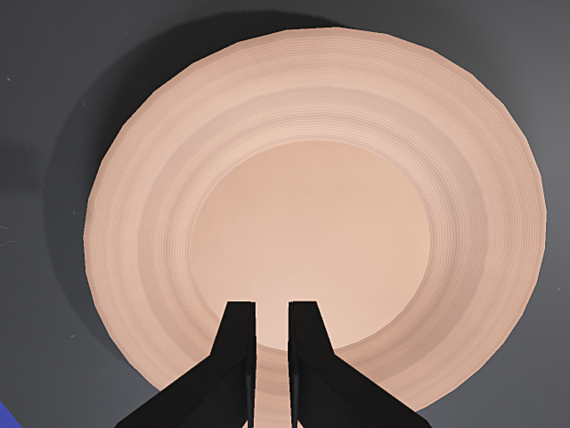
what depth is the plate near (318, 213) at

208mm.

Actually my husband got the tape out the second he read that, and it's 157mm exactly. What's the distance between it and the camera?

157mm.

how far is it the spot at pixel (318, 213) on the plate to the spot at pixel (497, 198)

67mm.

